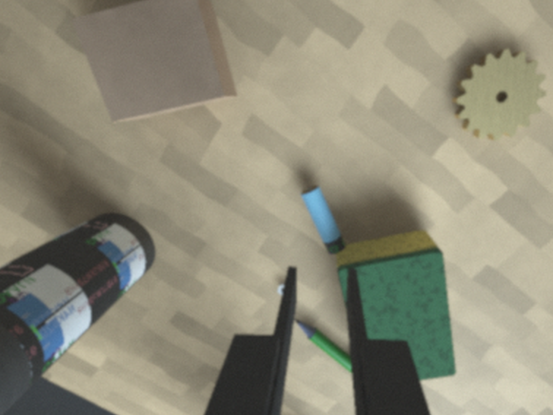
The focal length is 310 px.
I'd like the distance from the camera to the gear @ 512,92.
6.7 inches

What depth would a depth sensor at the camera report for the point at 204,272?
10.1 inches

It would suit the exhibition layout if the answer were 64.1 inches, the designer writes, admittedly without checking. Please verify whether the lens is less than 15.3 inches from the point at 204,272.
yes

